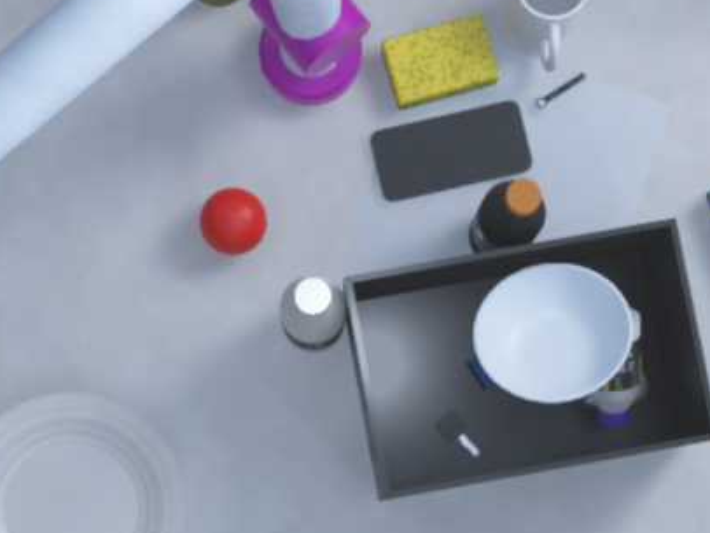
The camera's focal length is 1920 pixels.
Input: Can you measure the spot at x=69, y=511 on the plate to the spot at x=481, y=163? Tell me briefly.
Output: Around 1.7 ft.
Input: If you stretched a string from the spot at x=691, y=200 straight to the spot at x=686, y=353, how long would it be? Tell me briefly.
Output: Close to 0.7 ft.
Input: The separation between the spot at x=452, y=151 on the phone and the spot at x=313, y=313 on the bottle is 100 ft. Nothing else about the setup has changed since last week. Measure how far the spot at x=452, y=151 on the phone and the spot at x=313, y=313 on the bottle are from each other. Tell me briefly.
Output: 100 ft can't be right. It looks like about 1 ft.
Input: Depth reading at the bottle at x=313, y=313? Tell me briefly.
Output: Roughly 5.4 ft from the viewpoint.
